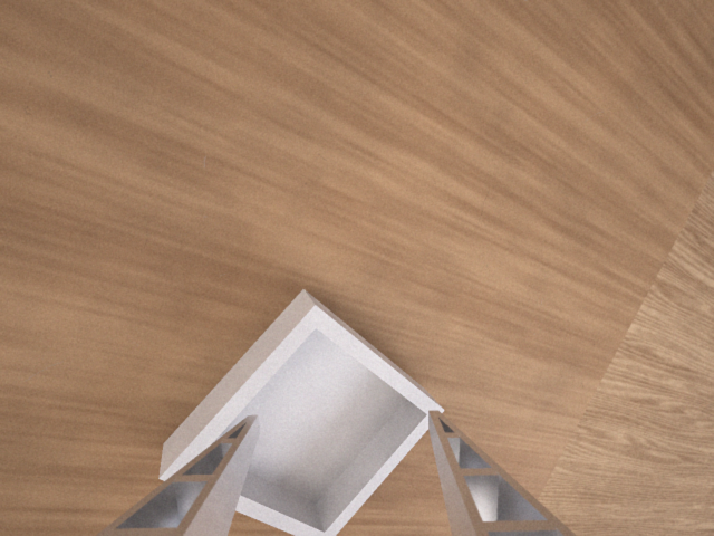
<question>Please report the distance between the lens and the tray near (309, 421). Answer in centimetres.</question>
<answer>19.4 cm from the camera.</answer>
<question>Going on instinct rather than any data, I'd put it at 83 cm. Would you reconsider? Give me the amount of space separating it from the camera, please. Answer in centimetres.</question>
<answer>I'd estimate 19.4 cm.</answer>
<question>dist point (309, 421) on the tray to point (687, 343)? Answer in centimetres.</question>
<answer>Around 227.7 cm, point to point.</answer>
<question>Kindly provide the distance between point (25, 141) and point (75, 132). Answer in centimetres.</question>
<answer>Estimated: 1.5 cm.</answer>
